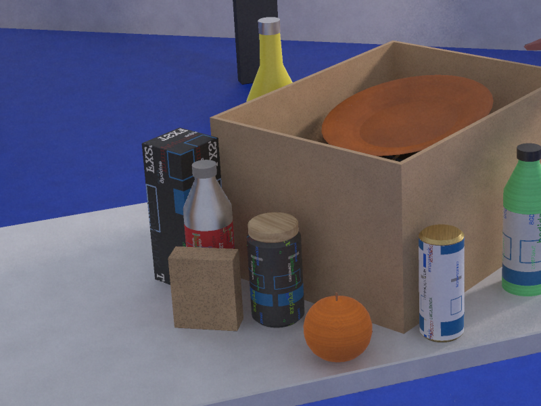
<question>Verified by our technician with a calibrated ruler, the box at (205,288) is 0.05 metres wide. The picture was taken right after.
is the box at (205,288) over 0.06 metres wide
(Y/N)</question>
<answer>N.</answer>
